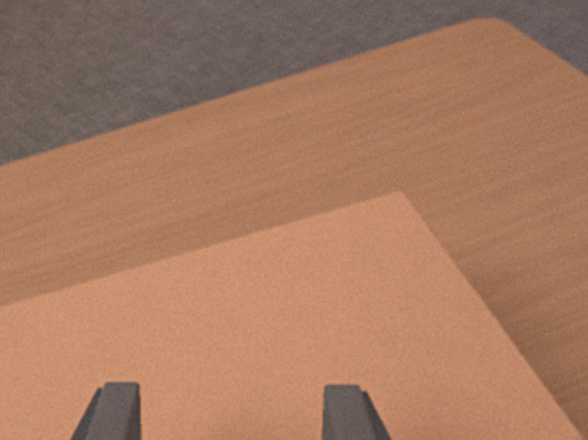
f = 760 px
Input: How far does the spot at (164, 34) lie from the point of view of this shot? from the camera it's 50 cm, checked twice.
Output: 50 cm
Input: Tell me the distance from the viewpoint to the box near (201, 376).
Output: 19.2 cm
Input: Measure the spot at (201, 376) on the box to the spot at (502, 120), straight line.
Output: 25.1 cm
